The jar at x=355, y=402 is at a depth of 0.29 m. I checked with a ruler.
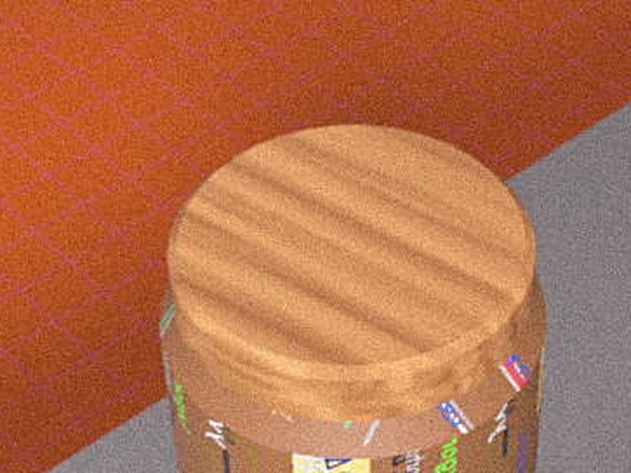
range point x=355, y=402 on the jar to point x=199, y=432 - 0.03 m
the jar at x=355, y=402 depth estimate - 0.29 m
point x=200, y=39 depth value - 1.31 m
